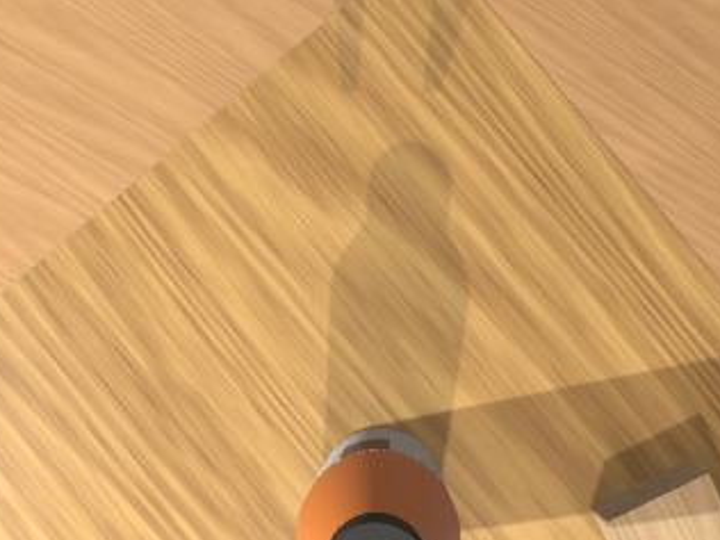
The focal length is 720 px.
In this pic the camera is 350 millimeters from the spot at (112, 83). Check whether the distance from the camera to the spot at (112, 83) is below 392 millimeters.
yes
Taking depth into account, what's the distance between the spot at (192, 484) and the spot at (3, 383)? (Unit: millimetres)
101 millimeters
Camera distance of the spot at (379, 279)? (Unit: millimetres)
333 millimeters
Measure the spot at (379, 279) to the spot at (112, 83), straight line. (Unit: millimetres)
155 millimeters
